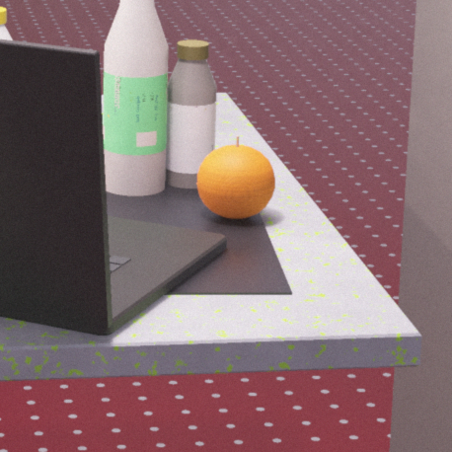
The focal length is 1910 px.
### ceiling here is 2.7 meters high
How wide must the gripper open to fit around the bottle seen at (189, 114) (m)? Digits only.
0.05

